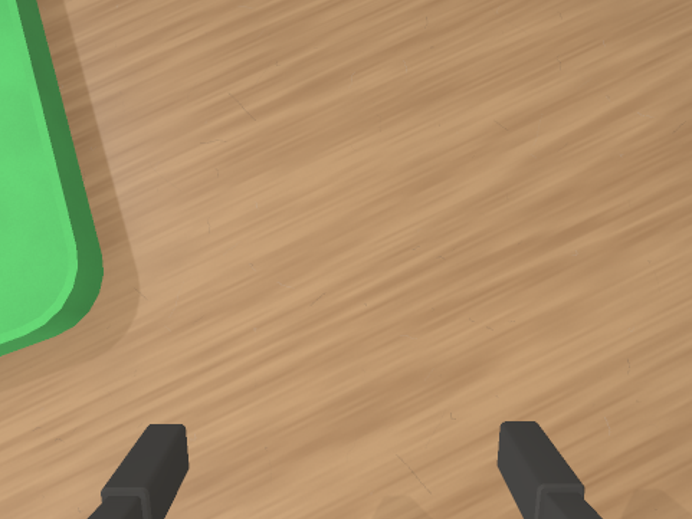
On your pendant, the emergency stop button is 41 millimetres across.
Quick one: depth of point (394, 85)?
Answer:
183 millimetres
